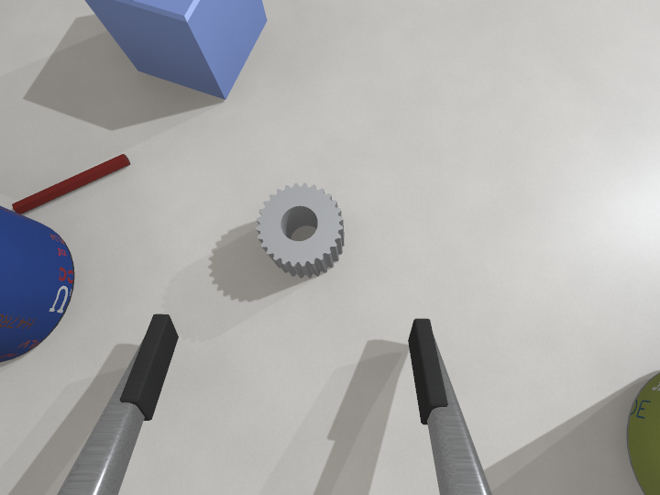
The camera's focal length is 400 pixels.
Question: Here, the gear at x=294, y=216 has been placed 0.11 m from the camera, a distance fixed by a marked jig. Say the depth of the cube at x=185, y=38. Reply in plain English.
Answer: Depth: 0.107 m.

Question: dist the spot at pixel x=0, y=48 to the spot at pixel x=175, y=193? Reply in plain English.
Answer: I get 0.091 m.

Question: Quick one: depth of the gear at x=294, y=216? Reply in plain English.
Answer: Using the given value, 0.11 m.

